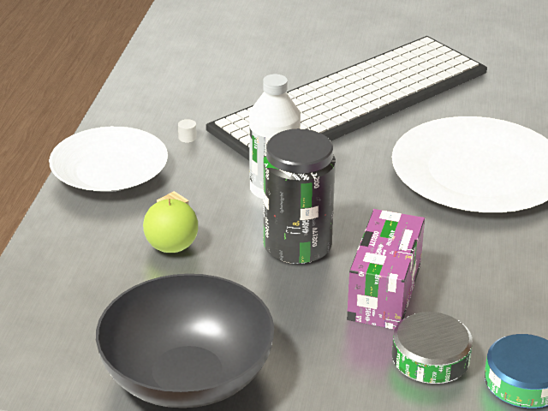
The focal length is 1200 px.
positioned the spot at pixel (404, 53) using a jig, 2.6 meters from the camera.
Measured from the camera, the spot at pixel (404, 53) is 2.6 meters away.
